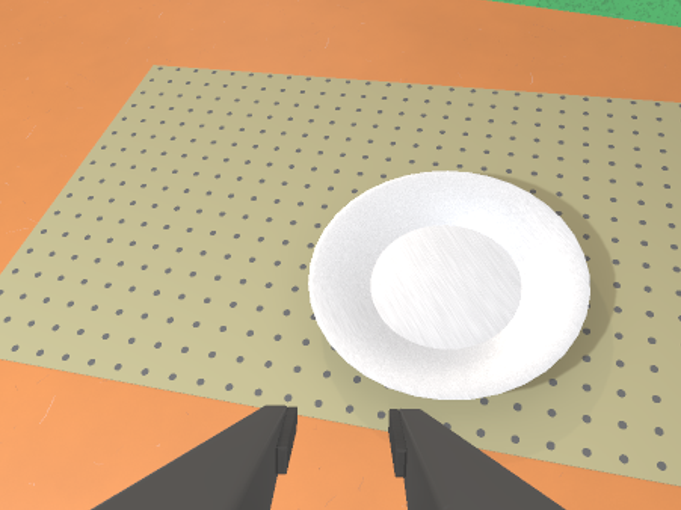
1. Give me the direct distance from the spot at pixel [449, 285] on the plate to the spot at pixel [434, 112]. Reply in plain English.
Between the spot at pixel [449, 285] on the plate and the spot at pixel [434, 112], the distance is 15.1 centimetres.
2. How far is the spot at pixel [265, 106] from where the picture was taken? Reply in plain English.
In camera coordinates, the spot at pixel [265, 106] has a depth of 43.3 centimetres.
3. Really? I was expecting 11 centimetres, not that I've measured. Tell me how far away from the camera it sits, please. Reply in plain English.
The spot at pixel [265, 106] sits 43.3 centimetres from the camera.
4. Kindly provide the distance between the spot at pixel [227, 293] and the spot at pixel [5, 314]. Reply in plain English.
Measured in 3D, the distance from the spot at pixel [227, 293] to the spot at pixel [5, 314] is 12.8 centimetres.
